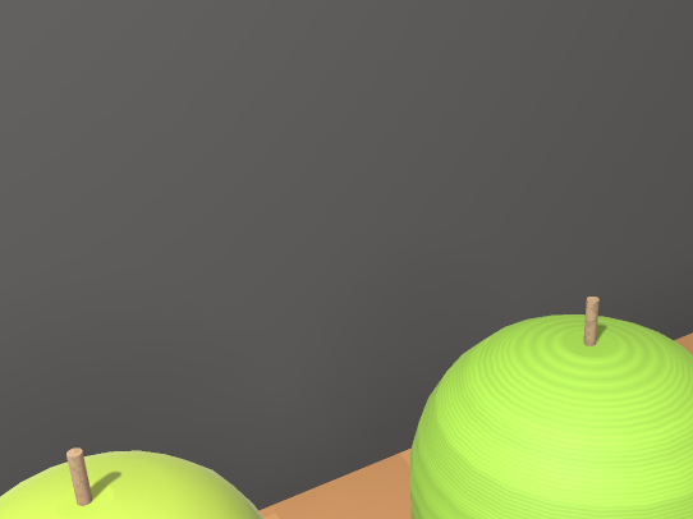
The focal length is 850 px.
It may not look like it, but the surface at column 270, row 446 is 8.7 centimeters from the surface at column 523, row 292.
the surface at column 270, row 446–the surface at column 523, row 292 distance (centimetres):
8.7
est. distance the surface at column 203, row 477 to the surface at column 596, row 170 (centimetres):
15
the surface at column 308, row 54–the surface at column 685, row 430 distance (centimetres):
11.4
